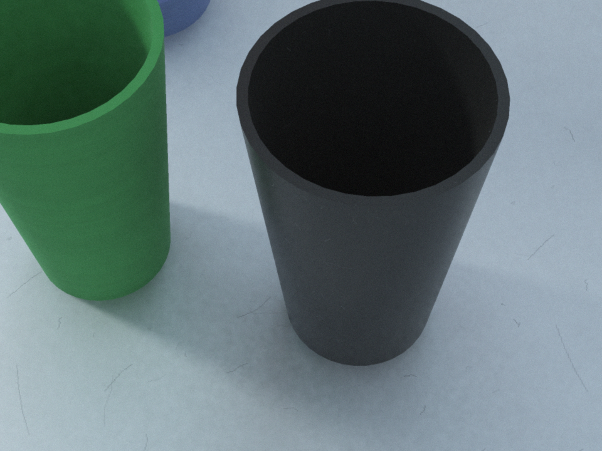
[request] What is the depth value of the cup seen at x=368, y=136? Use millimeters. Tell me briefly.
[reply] Approximately 344 millimetres.
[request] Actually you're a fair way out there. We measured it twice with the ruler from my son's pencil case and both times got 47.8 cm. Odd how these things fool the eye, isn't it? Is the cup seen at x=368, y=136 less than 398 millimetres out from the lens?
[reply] no
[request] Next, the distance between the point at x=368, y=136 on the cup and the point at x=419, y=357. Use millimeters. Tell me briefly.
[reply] It comes to 107 millimetres.
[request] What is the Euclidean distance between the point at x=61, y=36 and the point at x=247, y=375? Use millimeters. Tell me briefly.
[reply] It comes to 171 millimetres.
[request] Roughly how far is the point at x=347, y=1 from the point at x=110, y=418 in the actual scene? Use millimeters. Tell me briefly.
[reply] Straight line: 214 millimetres.
